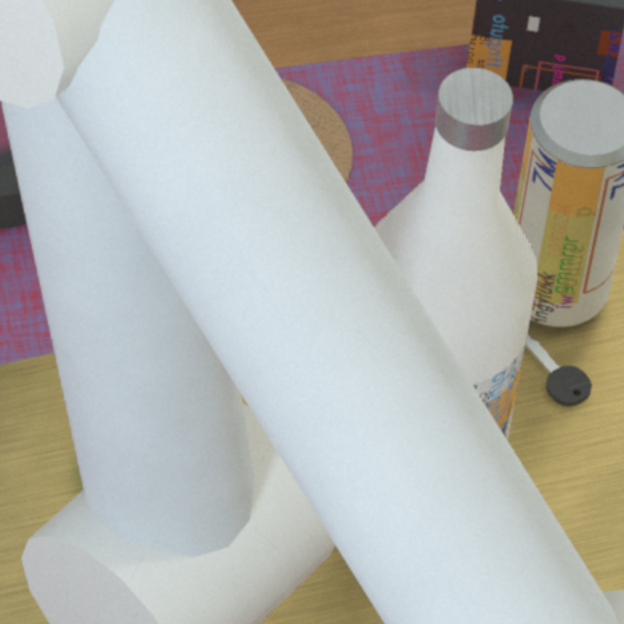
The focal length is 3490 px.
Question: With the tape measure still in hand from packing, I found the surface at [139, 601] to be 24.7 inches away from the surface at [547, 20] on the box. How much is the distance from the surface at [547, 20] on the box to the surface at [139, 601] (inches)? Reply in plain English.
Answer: Straight-line distance, the surface at [547, 20] on the box to the surface at [139, 601]: 24.7 inches.

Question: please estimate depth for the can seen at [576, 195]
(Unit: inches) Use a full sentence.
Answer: Measured from the camera, the can seen at [576, 195] is 76.2 inches away.

